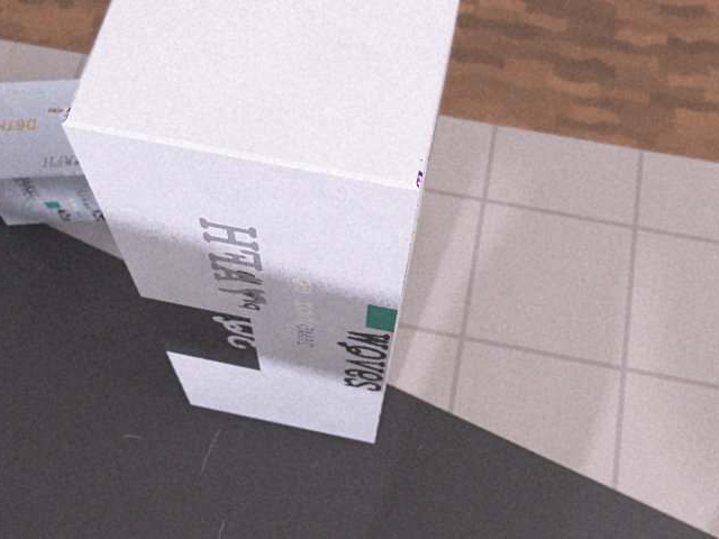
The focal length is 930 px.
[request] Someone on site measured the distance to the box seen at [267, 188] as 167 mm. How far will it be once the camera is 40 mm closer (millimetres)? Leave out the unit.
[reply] 127
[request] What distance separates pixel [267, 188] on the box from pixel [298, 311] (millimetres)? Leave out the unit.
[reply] 57
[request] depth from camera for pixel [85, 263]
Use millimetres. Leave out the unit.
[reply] 337
